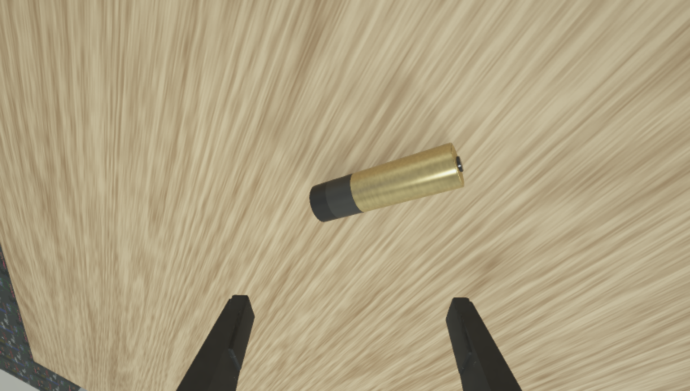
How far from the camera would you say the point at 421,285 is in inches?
approximately 6.9 inches

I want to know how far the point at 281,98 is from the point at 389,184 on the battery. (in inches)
approximately 2.4 inches

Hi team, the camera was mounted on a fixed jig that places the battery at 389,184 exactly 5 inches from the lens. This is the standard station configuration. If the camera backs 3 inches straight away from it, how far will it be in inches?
8 inches

